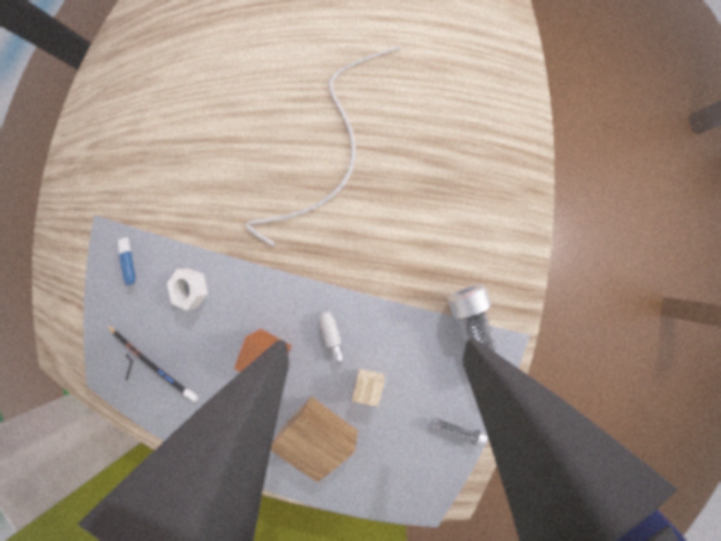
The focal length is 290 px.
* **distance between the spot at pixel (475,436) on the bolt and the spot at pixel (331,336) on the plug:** 15.6 cm
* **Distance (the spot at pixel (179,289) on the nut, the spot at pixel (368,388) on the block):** 18.8 cm
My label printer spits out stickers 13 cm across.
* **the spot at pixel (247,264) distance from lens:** 23.4 cm
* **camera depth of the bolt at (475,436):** 21.4 cm
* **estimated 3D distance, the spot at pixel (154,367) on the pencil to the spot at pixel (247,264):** 16 cm
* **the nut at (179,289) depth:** 23.1 cm
